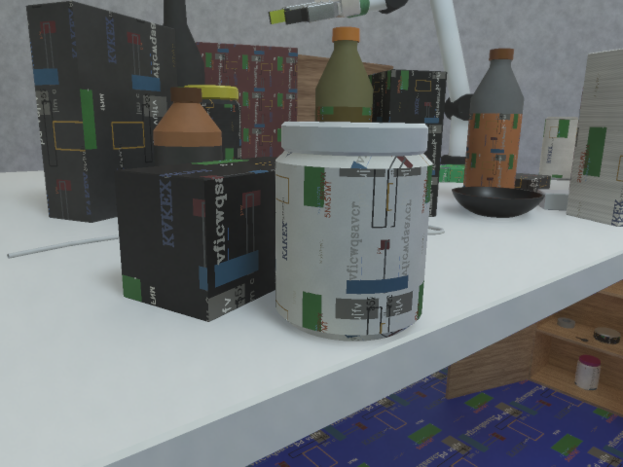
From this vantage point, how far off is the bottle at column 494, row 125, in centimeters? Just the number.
62.3
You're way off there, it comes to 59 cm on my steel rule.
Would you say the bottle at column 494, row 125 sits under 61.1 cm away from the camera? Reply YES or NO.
YES.
